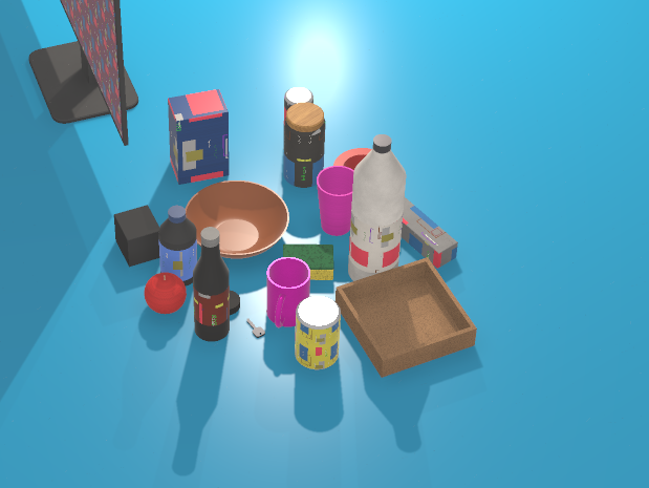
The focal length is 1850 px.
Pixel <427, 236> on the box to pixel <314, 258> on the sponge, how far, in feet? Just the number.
0.7
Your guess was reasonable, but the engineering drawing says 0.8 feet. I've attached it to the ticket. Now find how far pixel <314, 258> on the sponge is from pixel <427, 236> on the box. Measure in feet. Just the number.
0.8
